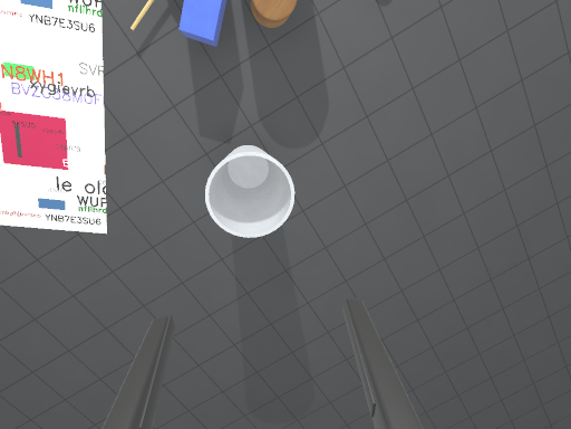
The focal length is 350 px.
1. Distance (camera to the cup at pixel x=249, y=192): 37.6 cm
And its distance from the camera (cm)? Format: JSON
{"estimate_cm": 37.6}
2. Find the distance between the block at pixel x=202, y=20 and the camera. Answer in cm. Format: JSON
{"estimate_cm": 29.3}
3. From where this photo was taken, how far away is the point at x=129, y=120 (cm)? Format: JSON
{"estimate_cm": 35.4}
